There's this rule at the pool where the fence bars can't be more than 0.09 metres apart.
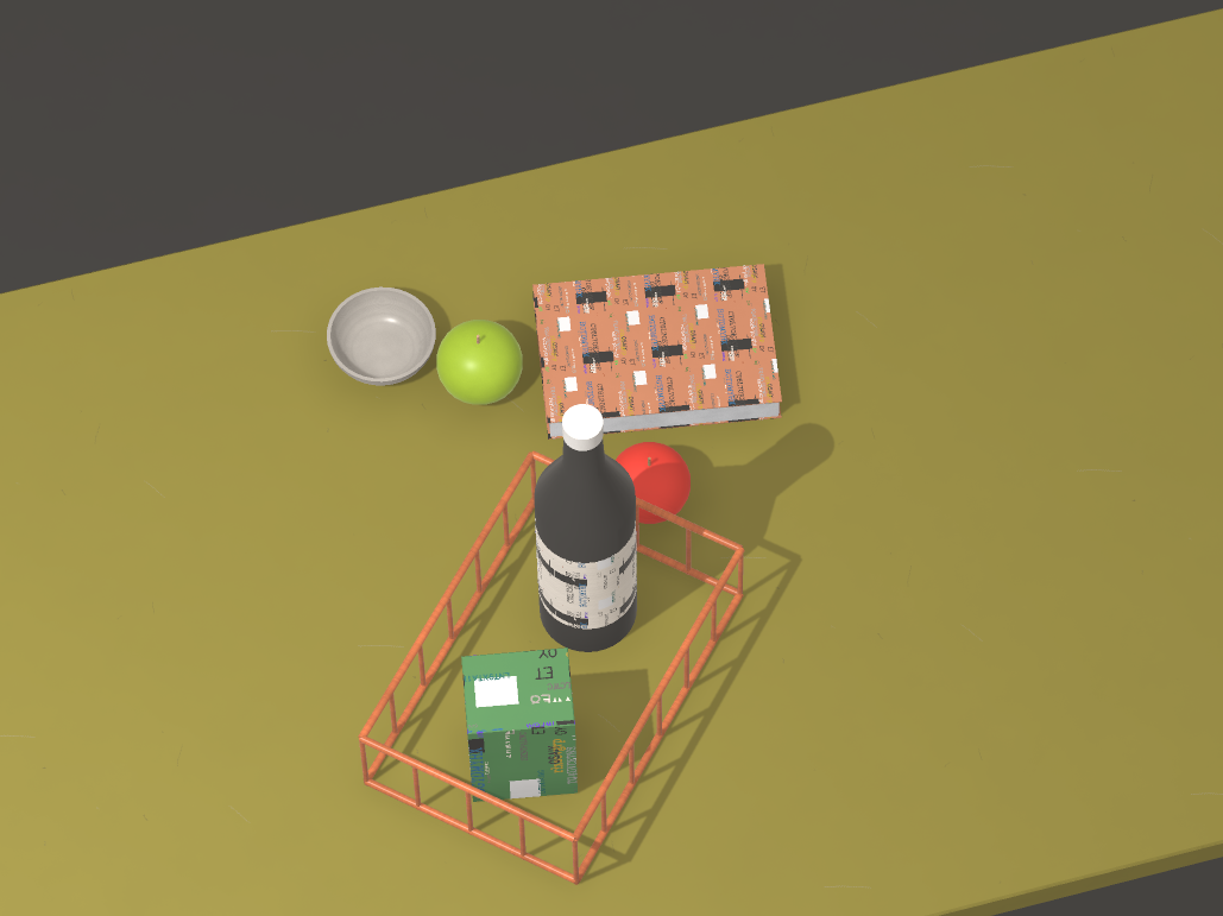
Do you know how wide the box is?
approx. 0.08 metres
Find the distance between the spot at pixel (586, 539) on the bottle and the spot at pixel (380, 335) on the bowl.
approx. 0.38 metres
